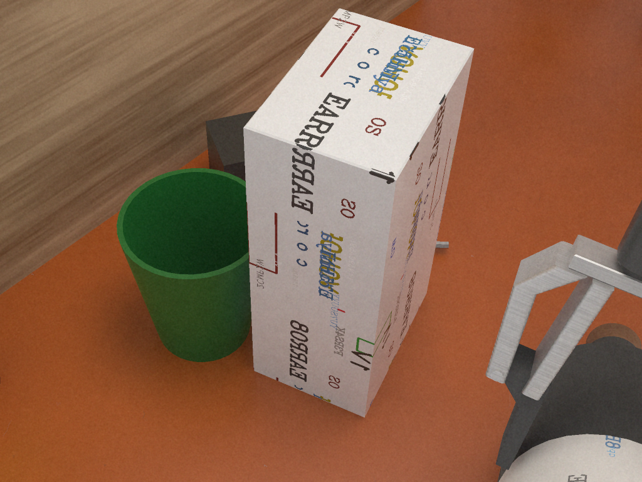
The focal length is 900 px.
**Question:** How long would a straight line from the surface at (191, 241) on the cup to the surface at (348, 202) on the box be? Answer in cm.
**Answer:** 16.7

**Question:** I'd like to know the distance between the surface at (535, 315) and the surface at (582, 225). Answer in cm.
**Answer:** 8.6

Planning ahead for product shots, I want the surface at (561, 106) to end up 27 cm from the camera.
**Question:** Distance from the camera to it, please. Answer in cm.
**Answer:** 67.2

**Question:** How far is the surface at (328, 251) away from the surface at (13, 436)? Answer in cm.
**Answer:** 20.7

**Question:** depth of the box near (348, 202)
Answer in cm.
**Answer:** 37.5

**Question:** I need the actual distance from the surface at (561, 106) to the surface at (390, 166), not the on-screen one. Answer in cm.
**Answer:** 35.5

